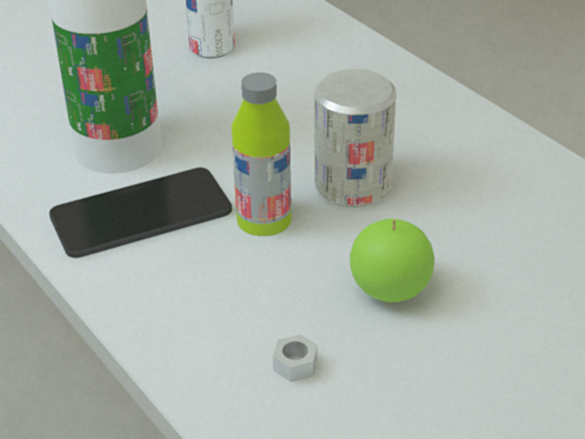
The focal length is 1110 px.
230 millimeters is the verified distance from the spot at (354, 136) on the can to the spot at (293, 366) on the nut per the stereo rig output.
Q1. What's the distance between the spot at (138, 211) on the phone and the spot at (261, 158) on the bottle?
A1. ~142 millimeters

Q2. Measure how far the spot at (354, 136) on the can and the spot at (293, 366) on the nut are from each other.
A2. 230 millimeters

